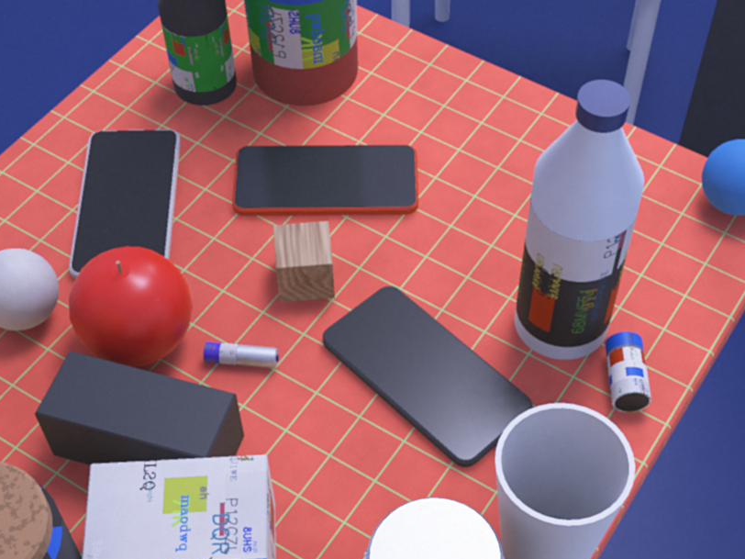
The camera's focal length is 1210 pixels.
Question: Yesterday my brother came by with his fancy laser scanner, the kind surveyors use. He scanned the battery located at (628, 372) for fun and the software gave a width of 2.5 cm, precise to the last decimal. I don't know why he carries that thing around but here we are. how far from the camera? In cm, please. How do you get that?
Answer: Actual size ≈ 2.5 cm (given)
Edge pixels: (608, 374), (646, 369)
Apparent size = √((646 − 608)² + (374 − 369)²) = 38 px
Distance from the camera = focal length × actual size / apparent size = 1210 × 2.5 / 38 = 79.6 cm
